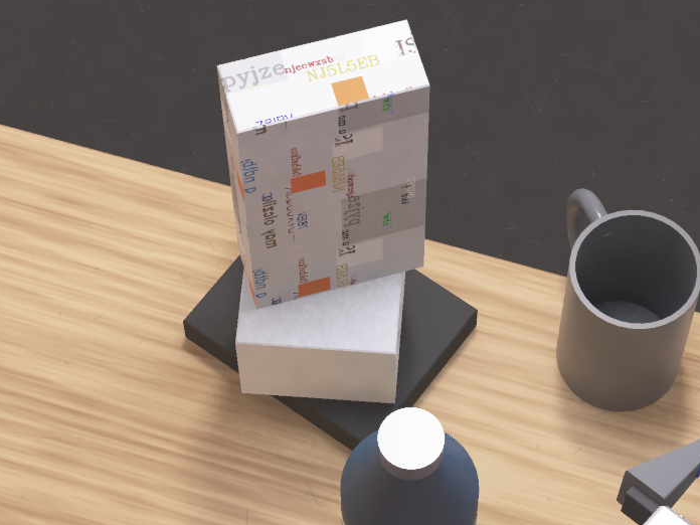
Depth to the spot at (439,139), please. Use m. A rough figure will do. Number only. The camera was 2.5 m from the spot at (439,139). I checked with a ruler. 2.5
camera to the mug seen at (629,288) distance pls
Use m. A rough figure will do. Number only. 1.32
